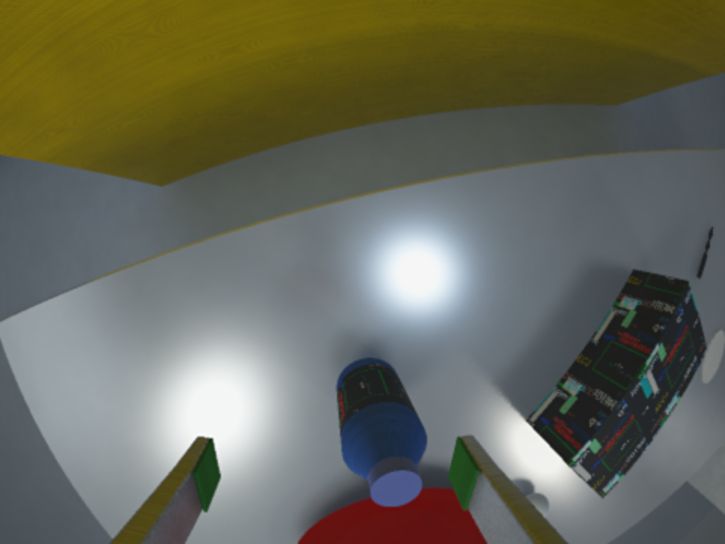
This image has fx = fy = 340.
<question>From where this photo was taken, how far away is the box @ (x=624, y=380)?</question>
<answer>24.5 cm</answer>
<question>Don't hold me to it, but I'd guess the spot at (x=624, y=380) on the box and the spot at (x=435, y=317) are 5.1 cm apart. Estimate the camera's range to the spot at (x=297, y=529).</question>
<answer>31 cm</answer>
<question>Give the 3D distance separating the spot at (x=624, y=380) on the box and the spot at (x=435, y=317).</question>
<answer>20.7 cm</answer>
